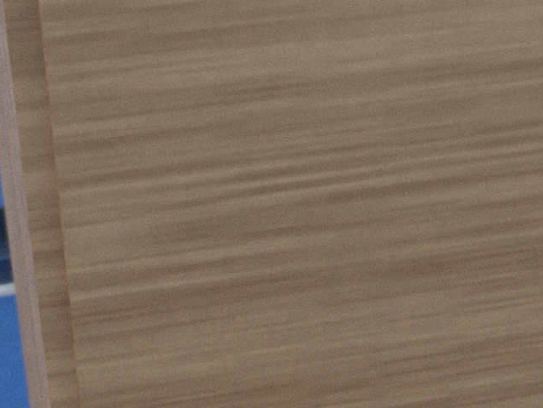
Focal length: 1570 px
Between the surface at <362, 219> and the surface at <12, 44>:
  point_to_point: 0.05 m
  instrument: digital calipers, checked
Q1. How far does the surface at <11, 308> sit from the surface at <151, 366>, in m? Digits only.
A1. 1.53

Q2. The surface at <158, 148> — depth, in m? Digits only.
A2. 0.18

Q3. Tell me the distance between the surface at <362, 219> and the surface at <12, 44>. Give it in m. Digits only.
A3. 0.05

